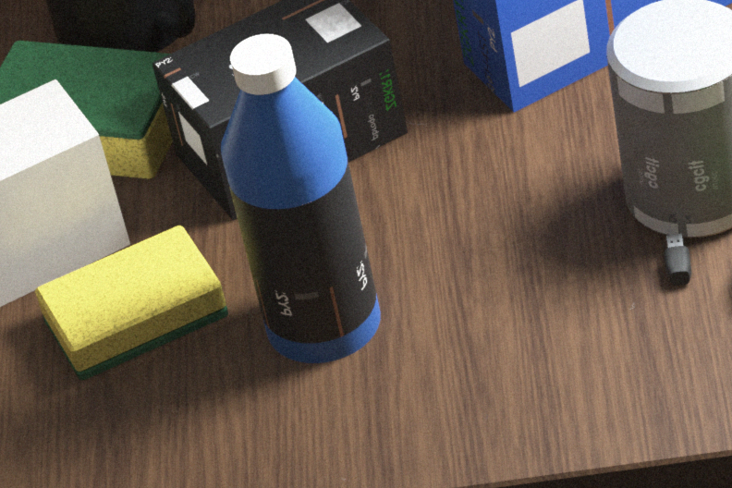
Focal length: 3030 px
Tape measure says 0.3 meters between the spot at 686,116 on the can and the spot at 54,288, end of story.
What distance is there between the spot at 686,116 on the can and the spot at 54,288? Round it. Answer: I'll go with the given 0.3 meters.
